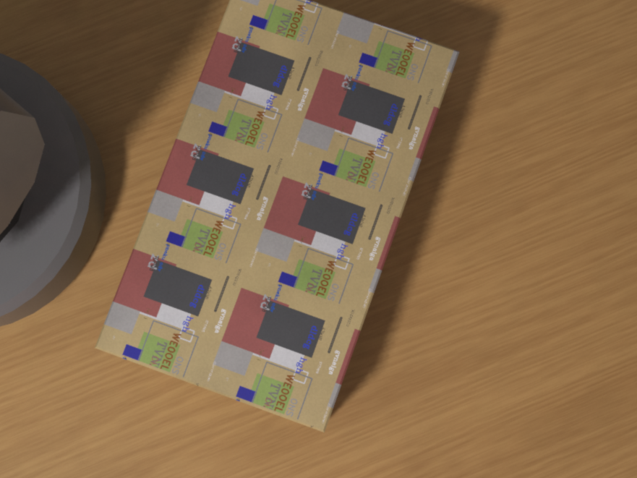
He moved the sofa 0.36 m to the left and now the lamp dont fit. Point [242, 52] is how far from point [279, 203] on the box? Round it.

0.07 m.

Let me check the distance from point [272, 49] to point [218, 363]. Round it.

0.14 m.

